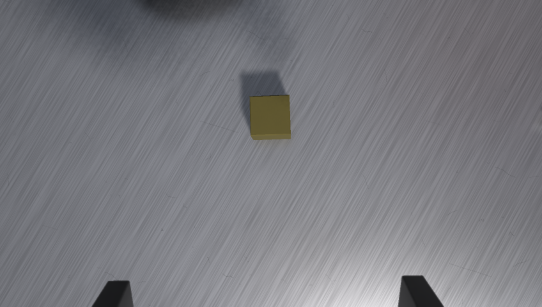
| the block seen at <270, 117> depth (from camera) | 0.27 m |
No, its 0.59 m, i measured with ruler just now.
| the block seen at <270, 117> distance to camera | 0.59 m |
